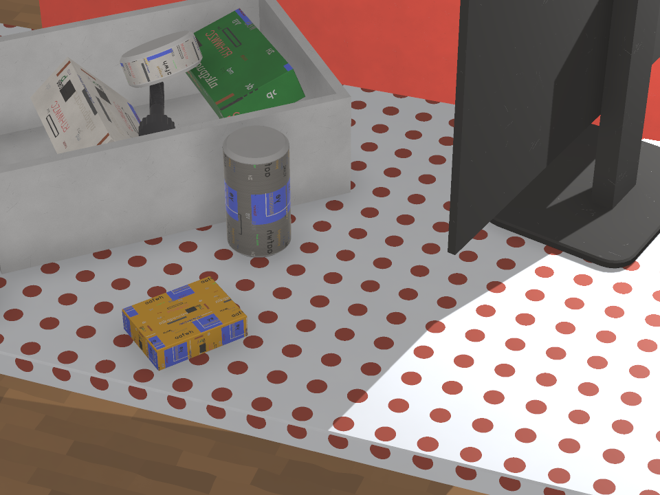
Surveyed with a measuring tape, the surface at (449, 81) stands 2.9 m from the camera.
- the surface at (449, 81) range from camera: 2.9 m
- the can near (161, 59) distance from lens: 2.23 m
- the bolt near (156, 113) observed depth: 2.23 m
